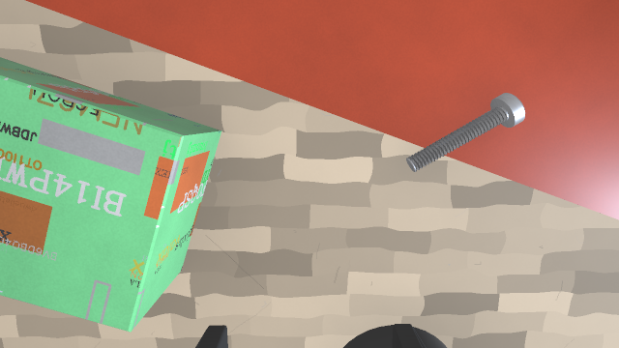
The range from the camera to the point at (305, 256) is 16.4cm.
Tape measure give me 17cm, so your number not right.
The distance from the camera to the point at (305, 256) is 17cm.
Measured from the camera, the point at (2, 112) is 10.5cm away.
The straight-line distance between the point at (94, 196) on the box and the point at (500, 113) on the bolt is 17cm.
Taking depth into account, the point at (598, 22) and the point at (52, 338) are 32.2cm apart.
